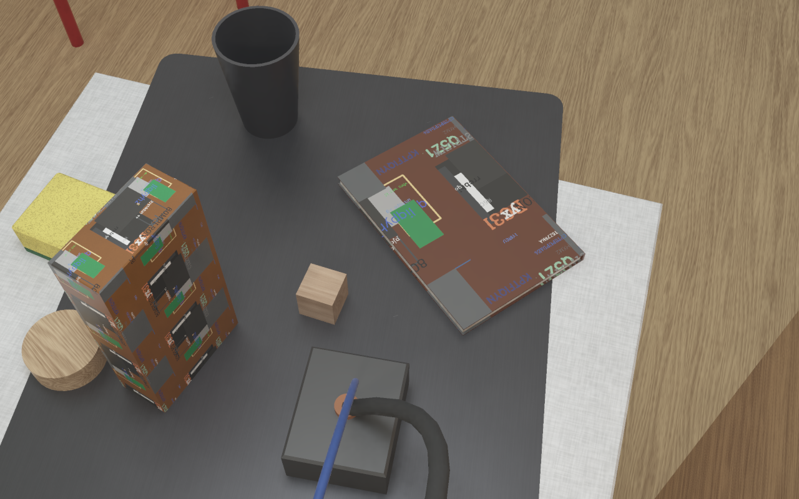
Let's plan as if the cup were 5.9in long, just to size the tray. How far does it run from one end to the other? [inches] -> around 4.5in
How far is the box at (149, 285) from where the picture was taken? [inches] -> around 22in
